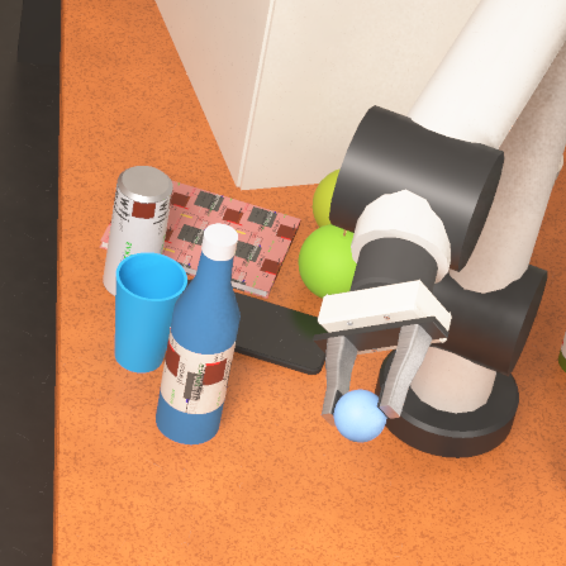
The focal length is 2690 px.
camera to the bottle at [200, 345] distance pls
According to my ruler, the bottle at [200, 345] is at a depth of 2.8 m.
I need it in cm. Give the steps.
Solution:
Distance = 280.0 cm (given)
No estimate is needed, so the answer is 280.0 cm.
